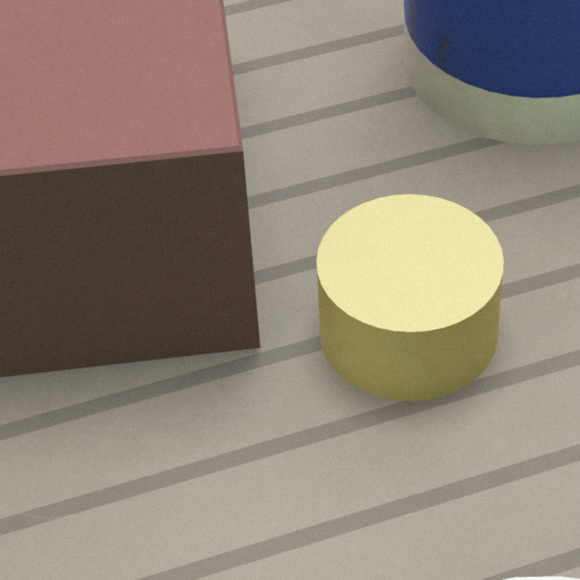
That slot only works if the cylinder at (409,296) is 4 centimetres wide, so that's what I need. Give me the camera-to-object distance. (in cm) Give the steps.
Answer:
Real size ≈ 3.7 cm
Endpoints: (318, 297), (500, 297)
Apparent size = 500 - 318 = 182 px
Focal length ≈ 1720 px
Distance = focal length * real size / apparent size = 1720 * 3.7 / 182 = 35.0 cm
